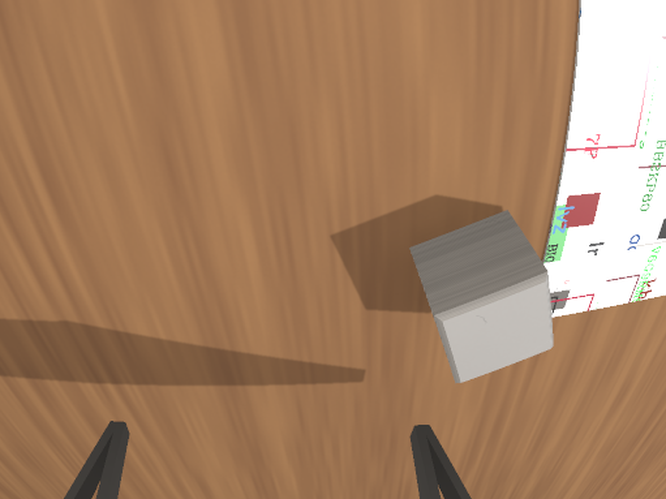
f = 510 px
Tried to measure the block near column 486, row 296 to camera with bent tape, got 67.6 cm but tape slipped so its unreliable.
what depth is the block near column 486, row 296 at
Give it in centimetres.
9.1 cm.

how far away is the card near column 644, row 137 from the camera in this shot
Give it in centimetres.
It's 9.9 cm away.

